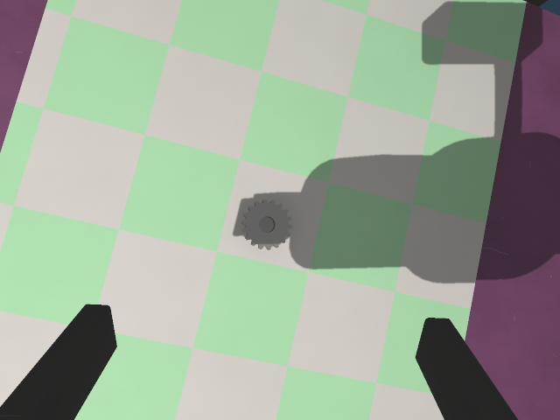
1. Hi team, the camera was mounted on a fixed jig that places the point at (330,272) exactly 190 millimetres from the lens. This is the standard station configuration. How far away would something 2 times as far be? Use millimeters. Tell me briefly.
It works out to 380 millimetres.
